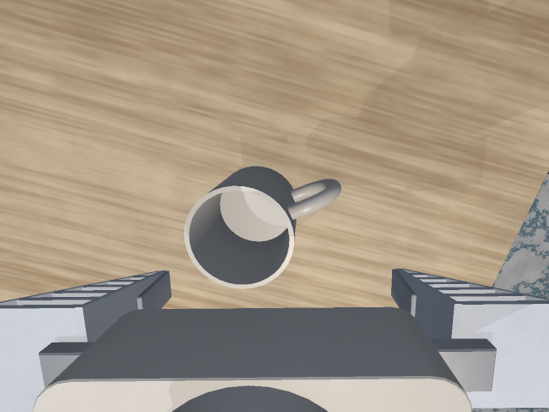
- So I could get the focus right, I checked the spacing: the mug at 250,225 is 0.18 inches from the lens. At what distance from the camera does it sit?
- I think there's been a mix-up: it looks like 10.6 inches, not 0.18 inches.
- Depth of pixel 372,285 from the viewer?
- The depth is 10.9 inches.
